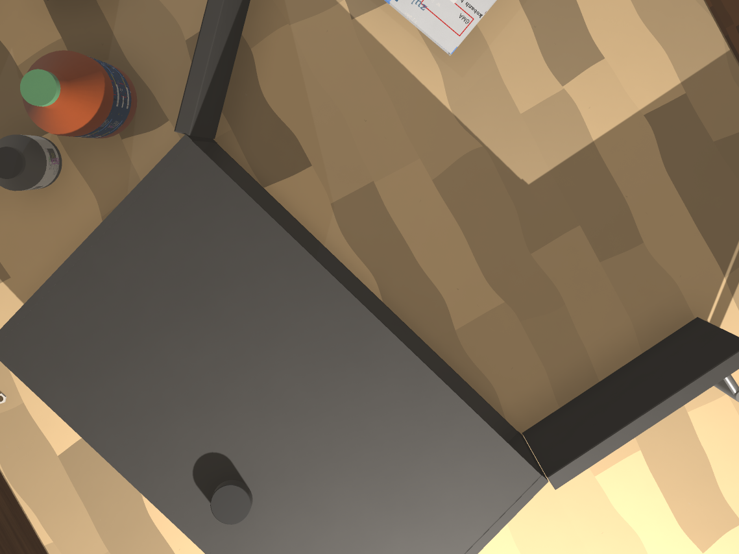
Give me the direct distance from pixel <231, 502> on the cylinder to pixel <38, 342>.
The distance is about 0.22 m.
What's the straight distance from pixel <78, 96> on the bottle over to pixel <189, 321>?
0.22 m
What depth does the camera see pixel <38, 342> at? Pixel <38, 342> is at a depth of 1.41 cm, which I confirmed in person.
Roughly 1.41 m. The 1.41 cm figure must have the wrong number or unit.
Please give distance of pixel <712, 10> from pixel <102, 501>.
Looks like 1.23 m.
